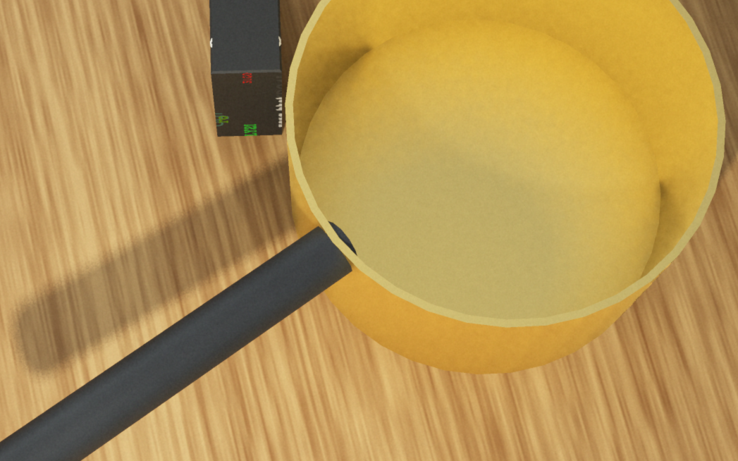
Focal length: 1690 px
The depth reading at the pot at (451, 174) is 73.8cm.
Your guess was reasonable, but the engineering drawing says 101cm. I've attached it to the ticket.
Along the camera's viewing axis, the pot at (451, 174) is 101cm out.
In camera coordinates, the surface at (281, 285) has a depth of 85cm.
